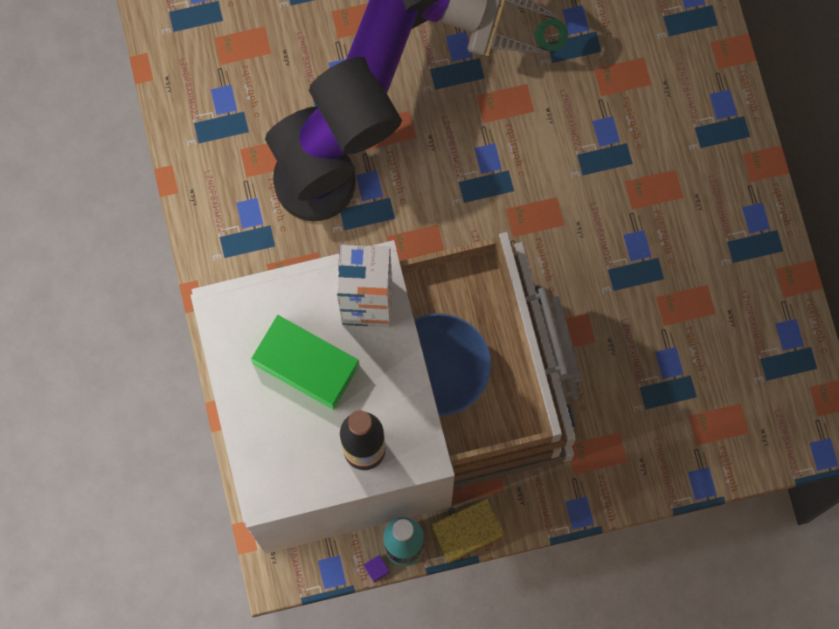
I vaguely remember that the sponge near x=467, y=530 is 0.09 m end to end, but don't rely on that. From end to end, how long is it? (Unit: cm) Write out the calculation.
Depth ~ 314.4 cm
Opposite edges: (439, 544), (495, 517)
Span in pixels = sqrt((495 - 439)**2 + (544 - 517)**2) = 62 px
Focal length ~ 2020 px
Physical span = depth * span in pixels / focal length = 314.4 * 62 / 2020 = 9.6 cm
